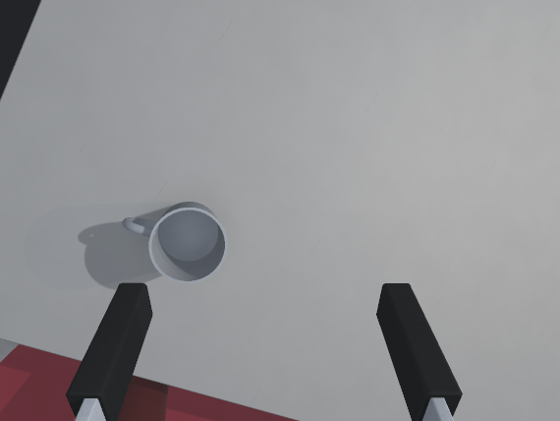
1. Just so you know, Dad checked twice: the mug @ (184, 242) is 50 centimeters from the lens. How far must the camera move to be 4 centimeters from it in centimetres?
46 centimeters.
